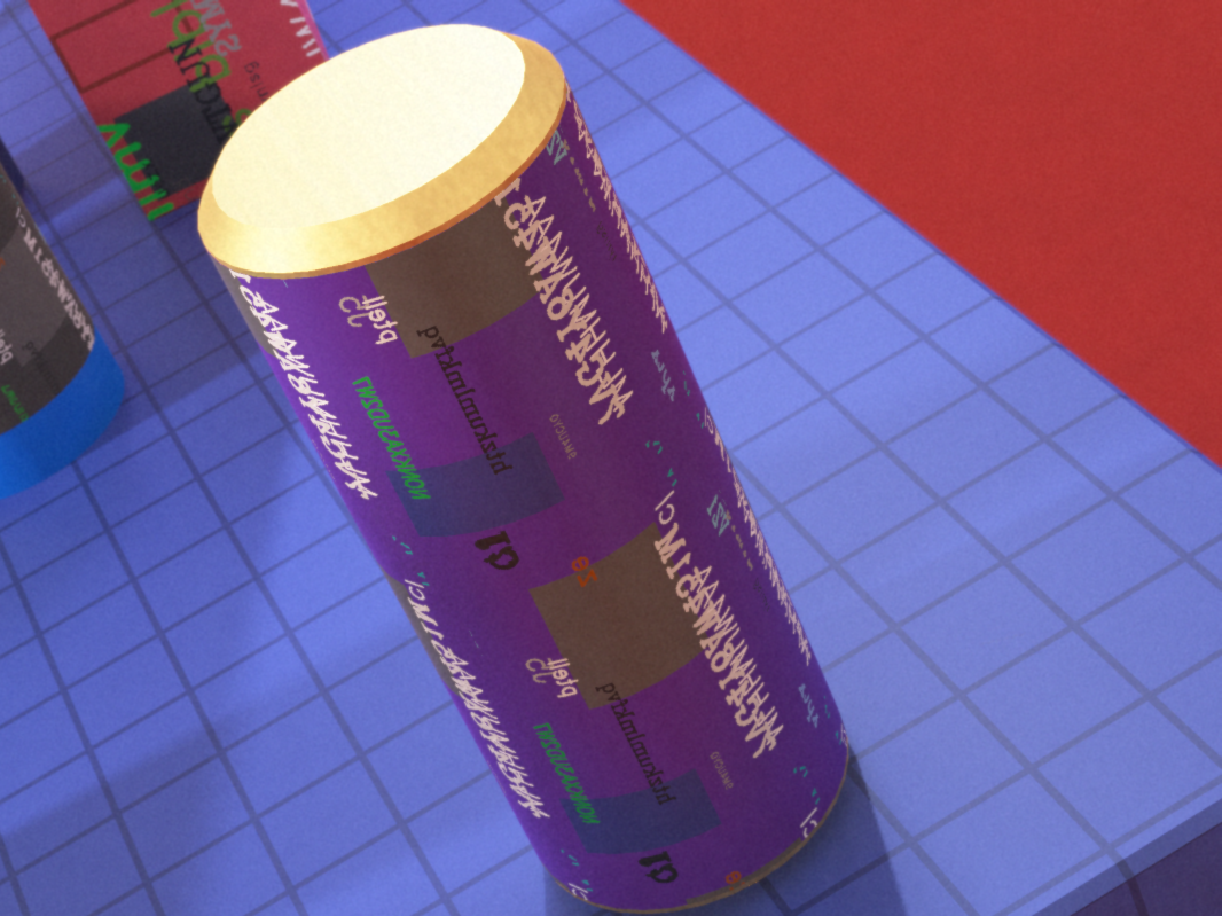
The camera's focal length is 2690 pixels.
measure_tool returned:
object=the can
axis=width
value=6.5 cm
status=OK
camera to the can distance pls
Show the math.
Real size = 6.5 cm (from the question)
Endpoints: (369, 547), (705, 401)
Apparent size = sqrt((705 - 369)^2 + (547 - 401)^2) = 366 px
Distance from the camera = focal length * real size / apparent size = 2690 * 6.5 / 366 = 47.8 cm
